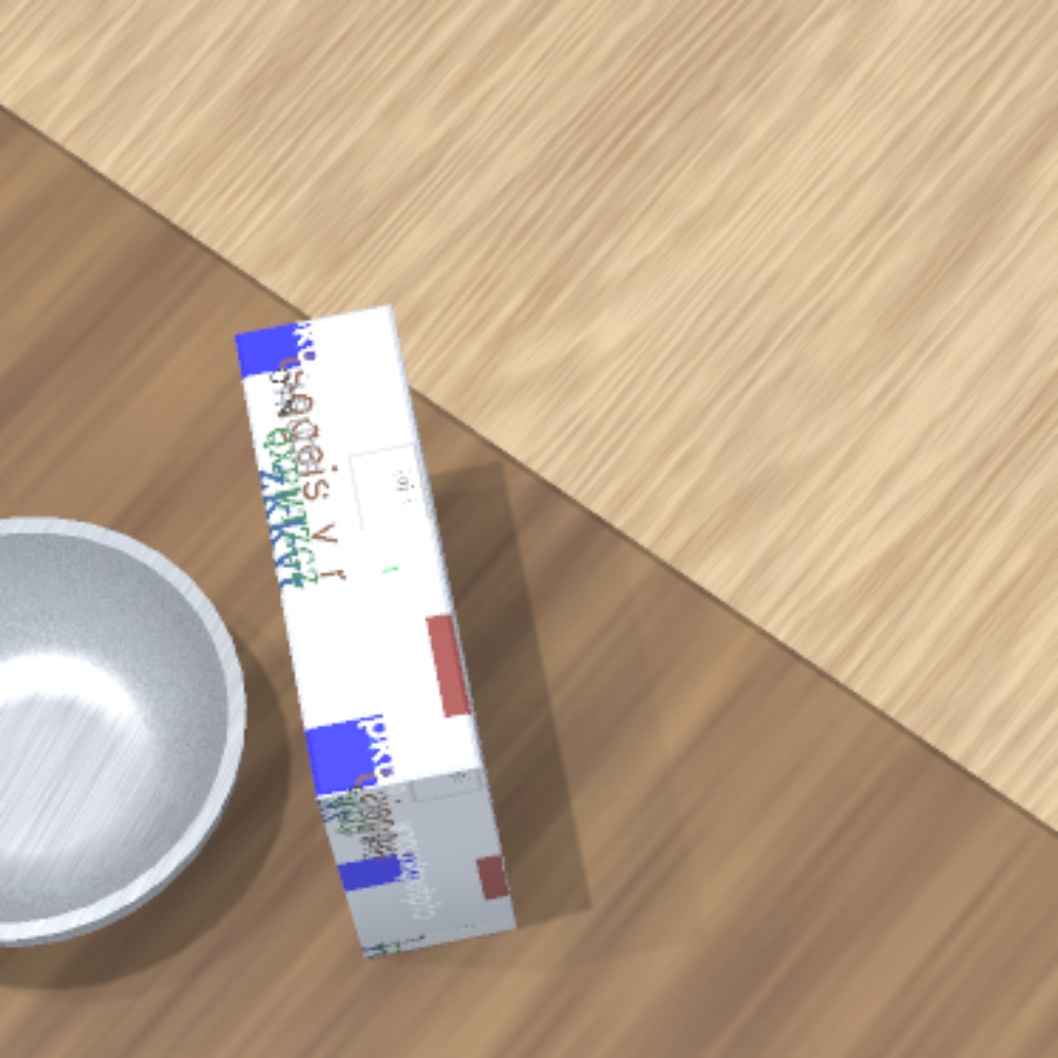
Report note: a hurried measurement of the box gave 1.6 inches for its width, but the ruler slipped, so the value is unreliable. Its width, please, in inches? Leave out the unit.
1.1
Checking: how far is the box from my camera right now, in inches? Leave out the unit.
30.6
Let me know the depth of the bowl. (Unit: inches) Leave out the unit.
33.4
